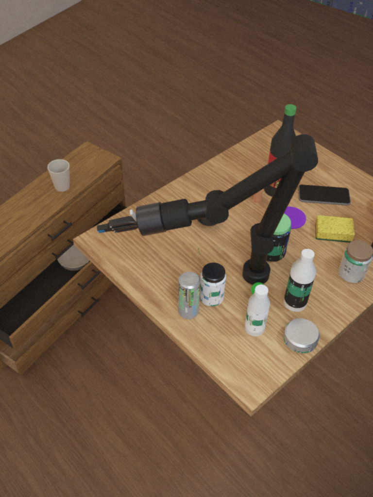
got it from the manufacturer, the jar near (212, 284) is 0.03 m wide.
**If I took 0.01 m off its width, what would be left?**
0.02 m

